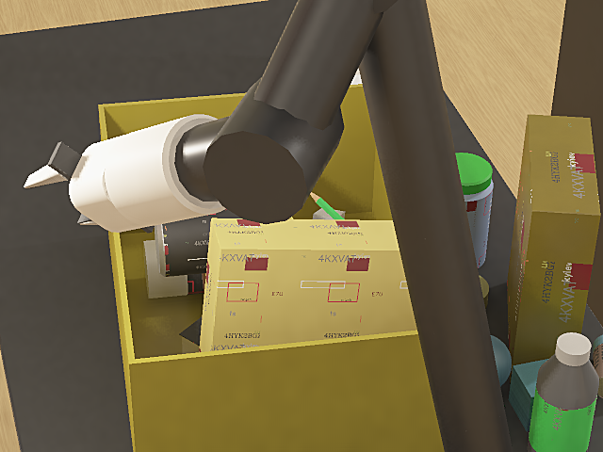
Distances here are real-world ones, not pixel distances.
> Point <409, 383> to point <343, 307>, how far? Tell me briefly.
Looks like 3.6 inches.
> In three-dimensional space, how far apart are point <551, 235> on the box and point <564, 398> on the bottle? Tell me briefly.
Estimated: 5.8 inches.
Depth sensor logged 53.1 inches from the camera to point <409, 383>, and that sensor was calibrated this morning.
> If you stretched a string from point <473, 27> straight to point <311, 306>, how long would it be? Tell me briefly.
Straight line: 89.8 inches.
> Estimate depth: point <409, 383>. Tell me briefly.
That's 53.1 inches.
